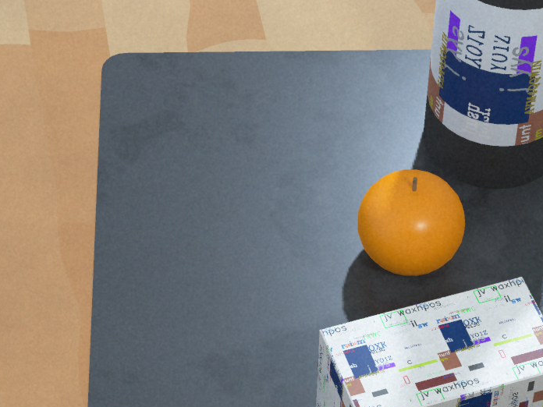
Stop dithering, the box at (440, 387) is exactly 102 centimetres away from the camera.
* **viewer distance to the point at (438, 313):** 105 centimetres
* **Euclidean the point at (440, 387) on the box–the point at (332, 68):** 31 centimetres
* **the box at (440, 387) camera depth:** 102 centimetres
